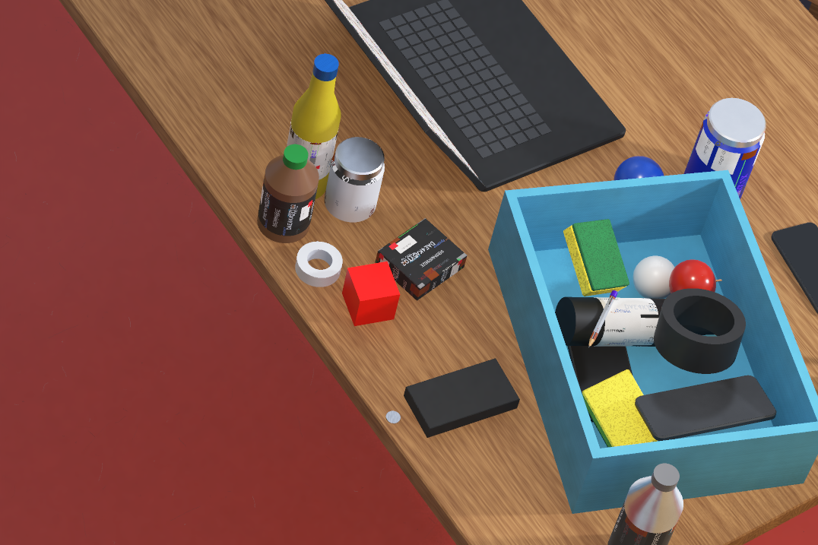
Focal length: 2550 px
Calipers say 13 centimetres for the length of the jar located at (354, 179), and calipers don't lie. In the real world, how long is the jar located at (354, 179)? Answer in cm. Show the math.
True size = 13.0 cm, as given
There's nothing to calculate: the length is 13.0 cm.
